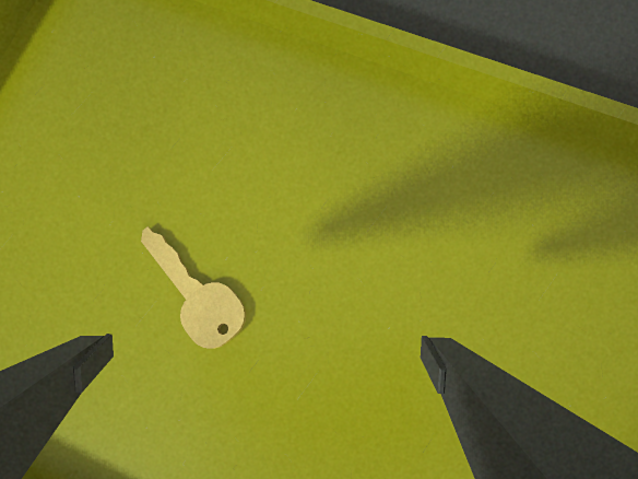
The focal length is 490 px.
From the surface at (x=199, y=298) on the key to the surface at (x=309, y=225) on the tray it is 4.9 cm.
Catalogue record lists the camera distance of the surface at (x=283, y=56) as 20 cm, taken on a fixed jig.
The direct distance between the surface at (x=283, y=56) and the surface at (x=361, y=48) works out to 3.2 cm.
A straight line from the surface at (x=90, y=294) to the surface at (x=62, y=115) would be 7.6 cm long.
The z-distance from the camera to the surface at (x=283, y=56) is 20 cm.
